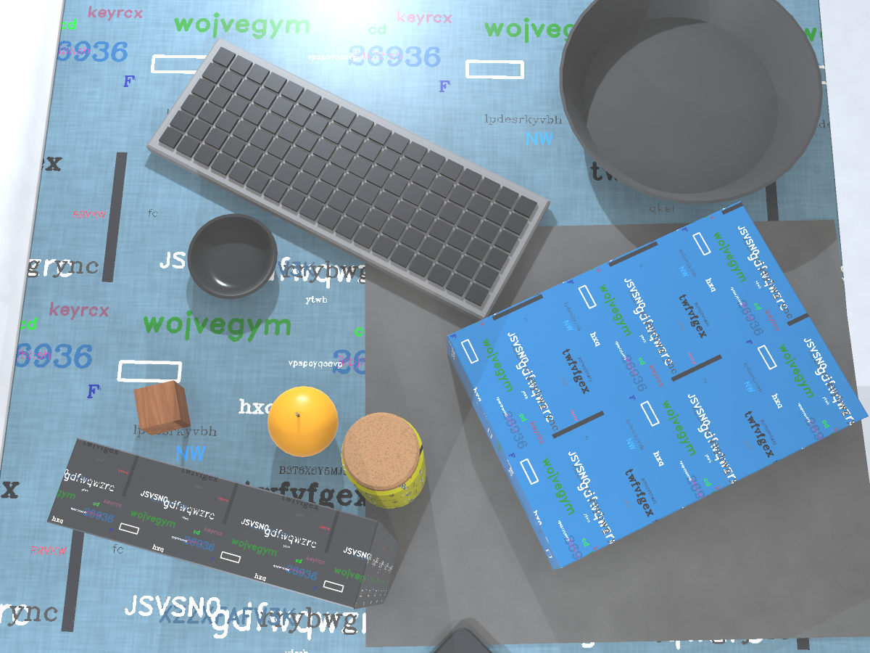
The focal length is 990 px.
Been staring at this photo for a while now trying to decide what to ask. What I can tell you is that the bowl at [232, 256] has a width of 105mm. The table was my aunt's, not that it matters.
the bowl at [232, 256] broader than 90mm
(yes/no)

Yes.

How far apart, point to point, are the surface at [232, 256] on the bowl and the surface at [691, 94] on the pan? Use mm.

602

